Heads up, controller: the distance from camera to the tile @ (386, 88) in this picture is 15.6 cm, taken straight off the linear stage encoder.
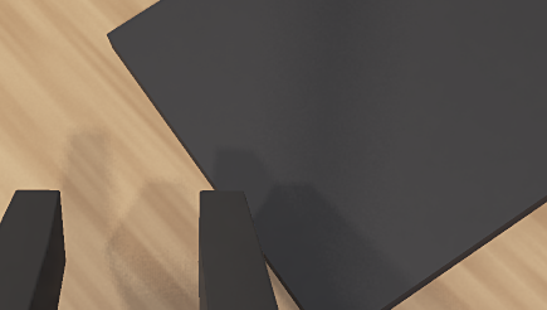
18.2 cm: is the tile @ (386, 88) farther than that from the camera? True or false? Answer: false
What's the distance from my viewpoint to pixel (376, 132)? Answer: 15.3 cm
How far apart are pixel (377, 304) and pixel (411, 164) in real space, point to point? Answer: 2.3 cm
